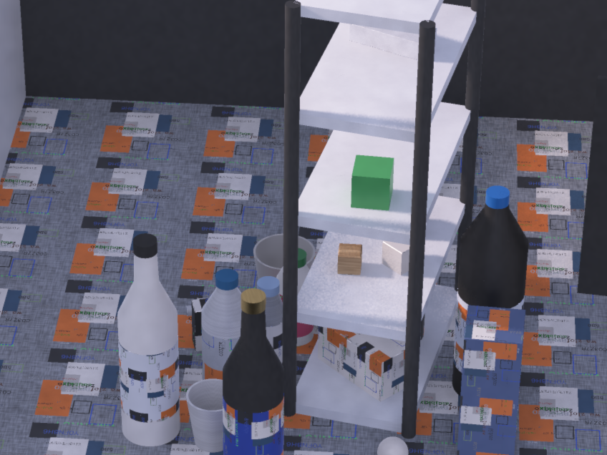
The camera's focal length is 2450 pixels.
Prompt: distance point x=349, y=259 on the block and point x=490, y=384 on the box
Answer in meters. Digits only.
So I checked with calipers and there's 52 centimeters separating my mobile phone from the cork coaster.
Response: 0.26

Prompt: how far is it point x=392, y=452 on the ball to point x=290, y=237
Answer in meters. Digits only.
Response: 0.31

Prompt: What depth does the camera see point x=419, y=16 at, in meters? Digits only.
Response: 2.86

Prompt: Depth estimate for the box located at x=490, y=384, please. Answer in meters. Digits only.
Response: 3.08

